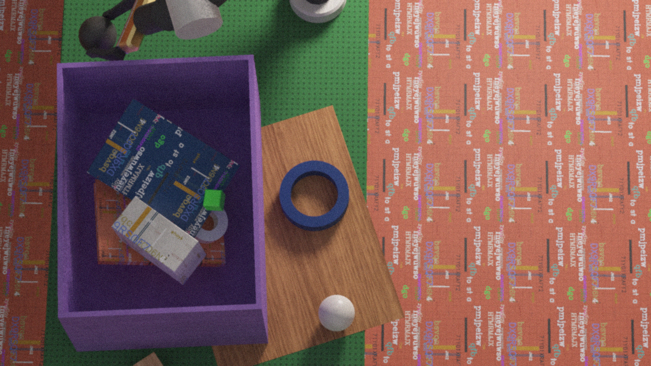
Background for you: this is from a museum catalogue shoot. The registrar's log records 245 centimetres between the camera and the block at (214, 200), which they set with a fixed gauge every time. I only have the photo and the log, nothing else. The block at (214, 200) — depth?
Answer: 245 centimetres
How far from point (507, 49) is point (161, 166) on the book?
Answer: 85 centimetres
